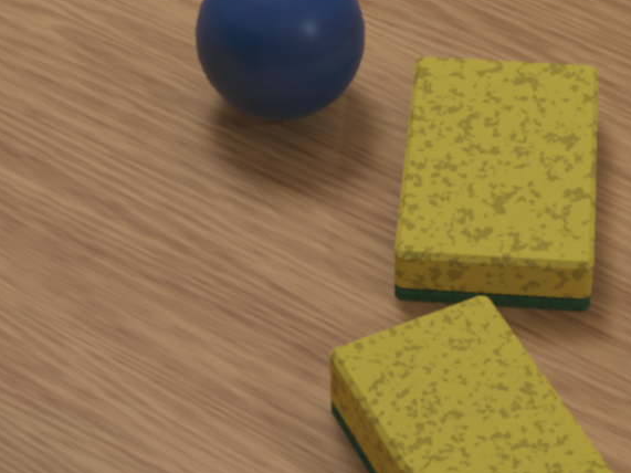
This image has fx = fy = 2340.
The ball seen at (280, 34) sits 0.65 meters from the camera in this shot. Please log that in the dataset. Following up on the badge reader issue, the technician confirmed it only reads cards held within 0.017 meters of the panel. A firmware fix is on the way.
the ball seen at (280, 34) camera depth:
0.65 meters
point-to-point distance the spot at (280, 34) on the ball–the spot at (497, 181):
0.073 meters
